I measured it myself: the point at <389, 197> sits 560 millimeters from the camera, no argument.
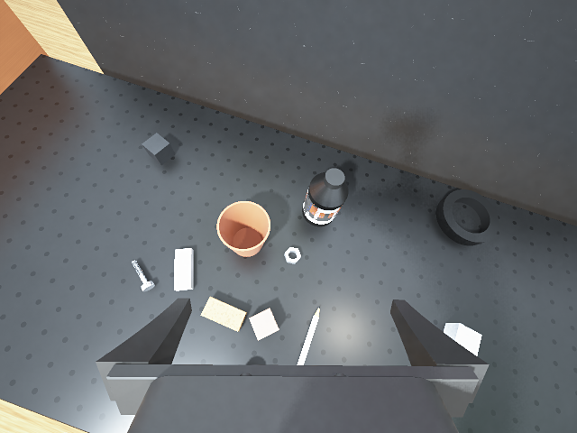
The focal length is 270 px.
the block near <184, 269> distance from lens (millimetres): 457
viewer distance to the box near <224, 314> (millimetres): 431
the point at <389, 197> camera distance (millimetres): 560
